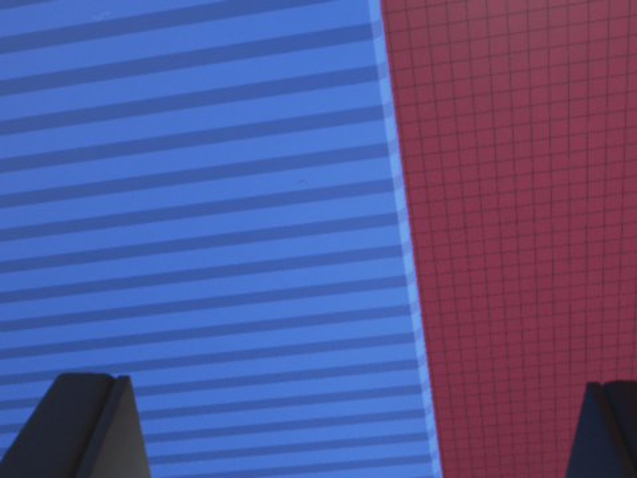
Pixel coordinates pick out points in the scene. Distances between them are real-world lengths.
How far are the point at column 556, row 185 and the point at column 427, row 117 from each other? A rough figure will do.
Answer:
0.25 m
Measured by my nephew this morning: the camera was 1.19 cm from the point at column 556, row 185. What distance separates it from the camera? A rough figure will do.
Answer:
I think there's been a mix-up: it looks like 1.19 m, not 1.19 cm.
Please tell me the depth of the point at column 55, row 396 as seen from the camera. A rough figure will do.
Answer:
0.09 m
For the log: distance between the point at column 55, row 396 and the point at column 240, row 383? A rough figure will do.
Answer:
0.13 m
